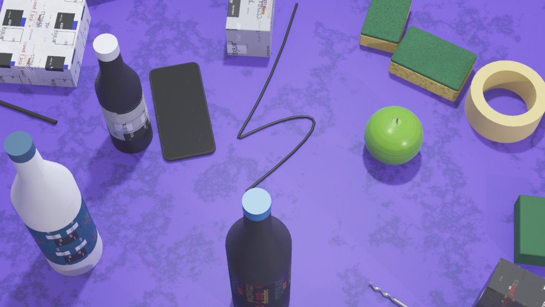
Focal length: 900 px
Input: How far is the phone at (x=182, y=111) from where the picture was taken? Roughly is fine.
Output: 131 cm.
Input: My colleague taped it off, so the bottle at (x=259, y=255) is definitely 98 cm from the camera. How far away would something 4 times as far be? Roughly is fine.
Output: 392 cm.
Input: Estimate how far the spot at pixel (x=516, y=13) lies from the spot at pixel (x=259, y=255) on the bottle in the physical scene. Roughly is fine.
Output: 66 cm.
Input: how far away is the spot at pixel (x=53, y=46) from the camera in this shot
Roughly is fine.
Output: 131 cm.
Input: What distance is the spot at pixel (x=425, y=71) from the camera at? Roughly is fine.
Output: 130 cm.
